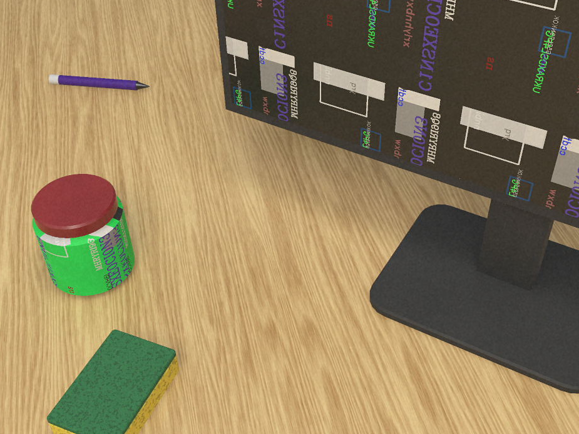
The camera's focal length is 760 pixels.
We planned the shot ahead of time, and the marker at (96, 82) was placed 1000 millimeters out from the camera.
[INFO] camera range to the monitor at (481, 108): 608 millimeters
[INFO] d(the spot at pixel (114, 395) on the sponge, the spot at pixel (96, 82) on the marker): 509 millimeters
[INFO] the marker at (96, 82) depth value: 1000 millimeters
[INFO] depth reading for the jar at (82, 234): 685 millimeters
